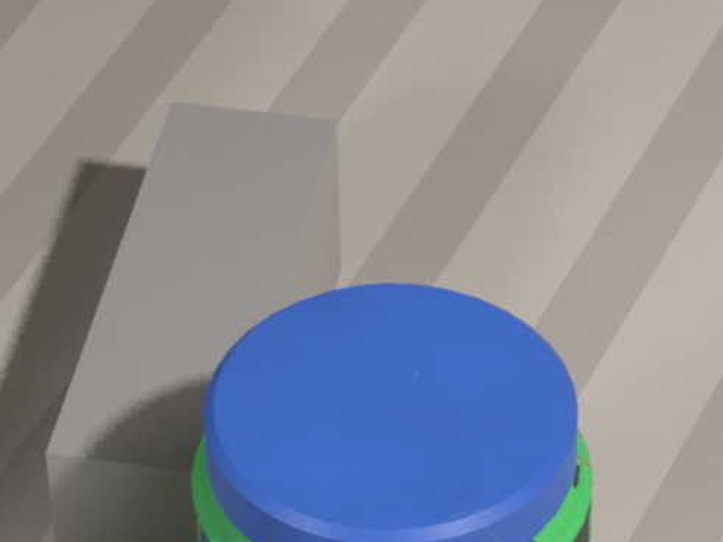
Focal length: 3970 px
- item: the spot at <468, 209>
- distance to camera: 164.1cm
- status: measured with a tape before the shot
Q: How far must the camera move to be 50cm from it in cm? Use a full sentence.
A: That would be 114.1cm.
